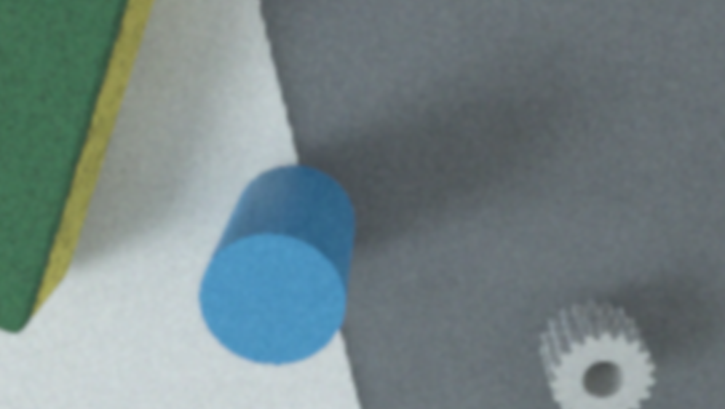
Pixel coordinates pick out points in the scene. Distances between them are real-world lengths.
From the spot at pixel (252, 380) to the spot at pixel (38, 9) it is 4.9 inches.
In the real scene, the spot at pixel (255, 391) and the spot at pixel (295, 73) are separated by 3.9 inches, point to point.
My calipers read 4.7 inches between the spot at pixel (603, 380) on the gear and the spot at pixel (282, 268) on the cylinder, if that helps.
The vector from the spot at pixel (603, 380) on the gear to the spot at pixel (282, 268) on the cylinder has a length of 4.7 inches.
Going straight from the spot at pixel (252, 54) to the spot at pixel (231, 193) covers 1.7 inches.
